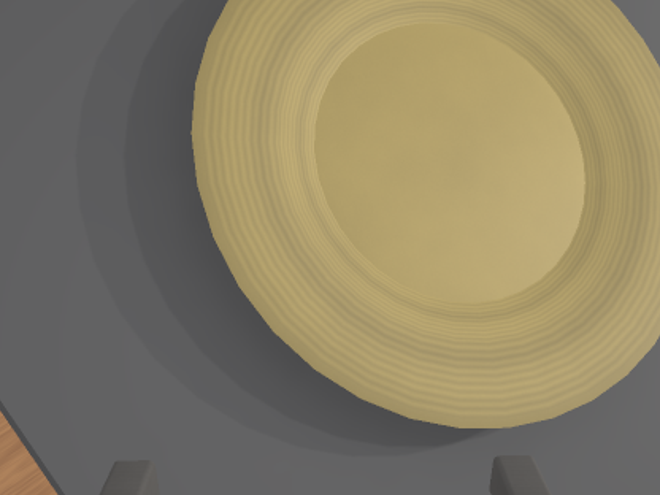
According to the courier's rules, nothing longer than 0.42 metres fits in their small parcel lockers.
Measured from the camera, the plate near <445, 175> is 0.21 metres away.
